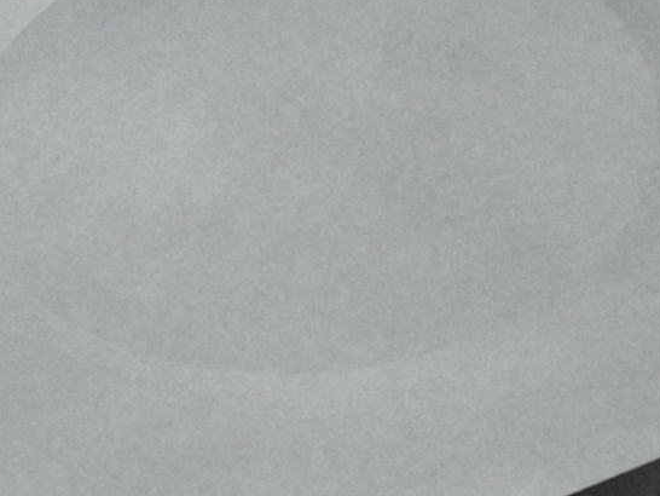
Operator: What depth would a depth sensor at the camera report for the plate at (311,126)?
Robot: Approx. 27.4 cm
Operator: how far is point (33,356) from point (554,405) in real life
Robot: Approx. 6.2 cm
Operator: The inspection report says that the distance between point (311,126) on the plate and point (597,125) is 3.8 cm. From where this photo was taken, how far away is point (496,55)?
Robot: Approx. 27.9 cm
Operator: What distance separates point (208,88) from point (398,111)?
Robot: Approx. 2.7 cm
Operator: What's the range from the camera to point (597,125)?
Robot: Approx. 26.7 cm
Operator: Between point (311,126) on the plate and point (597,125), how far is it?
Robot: 3.8 cm
